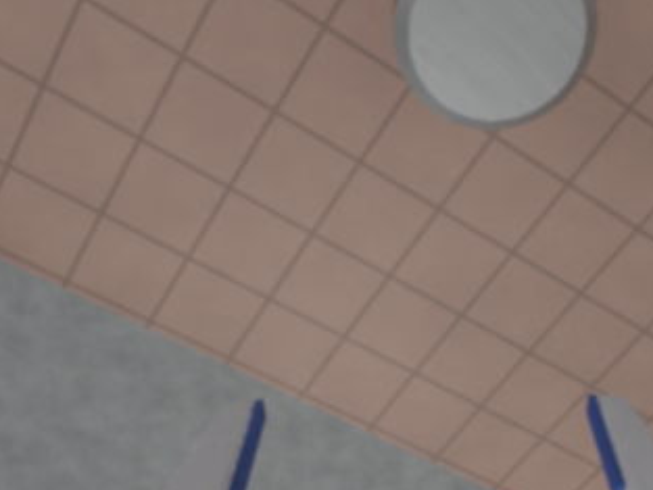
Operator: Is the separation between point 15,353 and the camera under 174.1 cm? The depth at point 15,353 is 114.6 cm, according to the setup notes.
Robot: yes
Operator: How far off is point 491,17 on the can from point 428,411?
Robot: 20.9 cm
